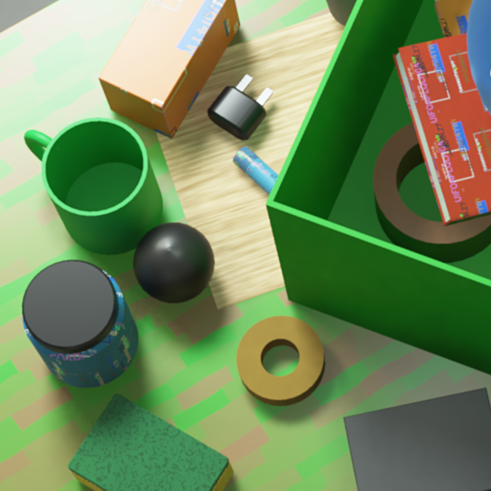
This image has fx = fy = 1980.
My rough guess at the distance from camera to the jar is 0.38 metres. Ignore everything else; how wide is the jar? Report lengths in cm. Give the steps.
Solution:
Distance from the camera ≈ 154.6 cm
Opposite edges: (34, 346), (125, 300)
Span in pixels = √((125 − 34)² + (346 − 300)²) = 102 px
Real span = distance from the camera × span in pixels / focal length = 154.6 × 102 / 1980 = 8.0 cm
